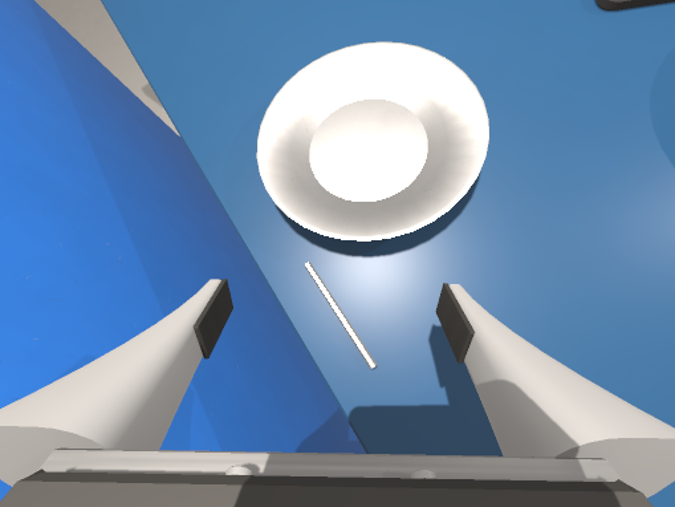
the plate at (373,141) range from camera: 7.8 inches.
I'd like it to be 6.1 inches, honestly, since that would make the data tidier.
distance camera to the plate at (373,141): 7.8 inches.
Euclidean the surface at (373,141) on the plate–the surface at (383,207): 2.2 inches.
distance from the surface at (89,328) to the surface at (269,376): 9.9 inches.
